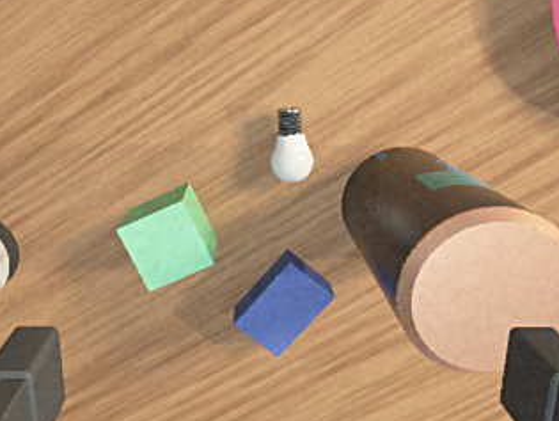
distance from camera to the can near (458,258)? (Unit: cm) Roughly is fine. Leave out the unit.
20
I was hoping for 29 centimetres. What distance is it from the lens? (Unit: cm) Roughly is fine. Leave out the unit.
20
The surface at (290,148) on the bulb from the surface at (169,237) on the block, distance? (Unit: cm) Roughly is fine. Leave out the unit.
8
